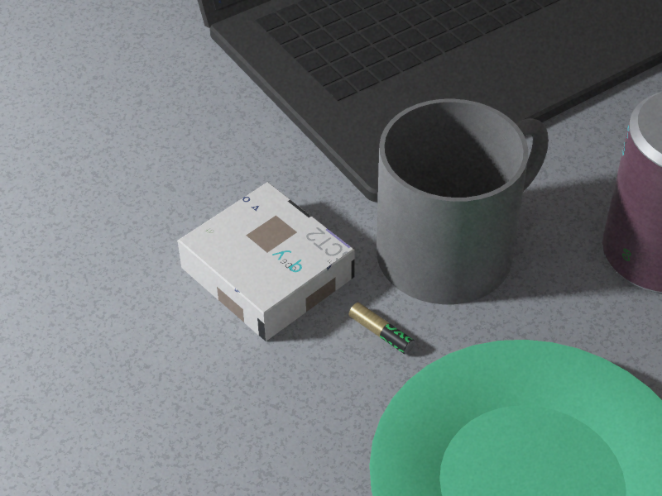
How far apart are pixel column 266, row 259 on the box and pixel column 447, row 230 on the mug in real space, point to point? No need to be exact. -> 5 inches
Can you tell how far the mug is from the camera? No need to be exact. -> 28 inches
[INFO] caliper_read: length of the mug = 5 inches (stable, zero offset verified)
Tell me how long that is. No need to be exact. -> 5 inches
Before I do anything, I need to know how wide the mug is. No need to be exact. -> 3 inches
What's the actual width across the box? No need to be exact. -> 3 inches
